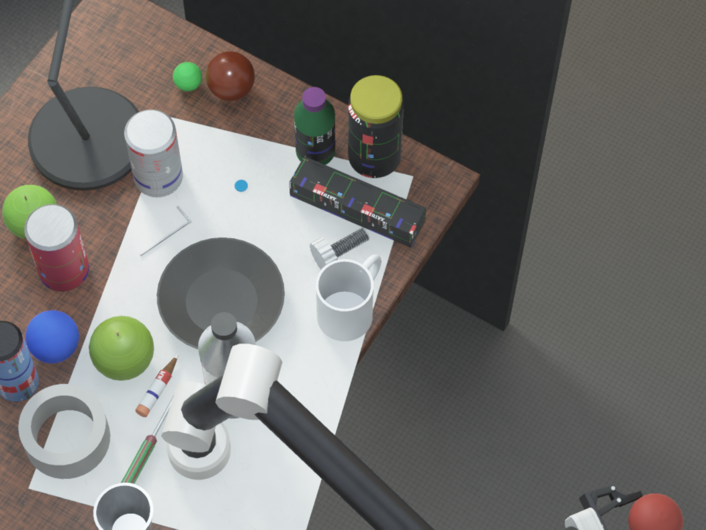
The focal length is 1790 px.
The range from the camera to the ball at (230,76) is 2.4 meters.
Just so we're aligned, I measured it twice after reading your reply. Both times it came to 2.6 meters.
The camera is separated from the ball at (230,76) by 2.6 meters.
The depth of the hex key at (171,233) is 2.6 meters.
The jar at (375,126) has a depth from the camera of 2.5 meters.
